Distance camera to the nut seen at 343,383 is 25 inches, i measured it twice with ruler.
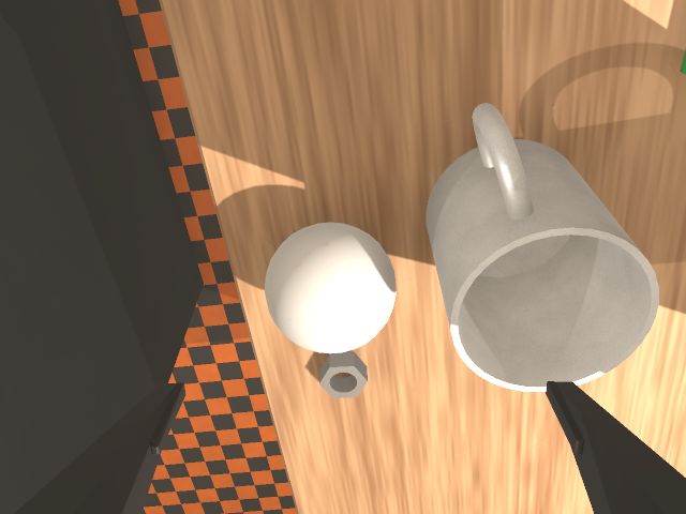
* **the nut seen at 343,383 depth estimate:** 25 inches.
